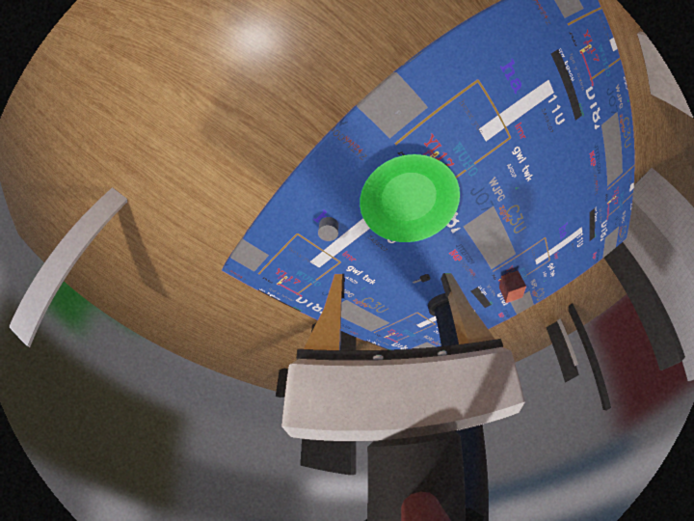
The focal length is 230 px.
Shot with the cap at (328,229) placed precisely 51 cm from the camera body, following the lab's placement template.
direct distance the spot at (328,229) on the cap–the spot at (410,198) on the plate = 19.2 cm
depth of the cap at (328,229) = 51 cm
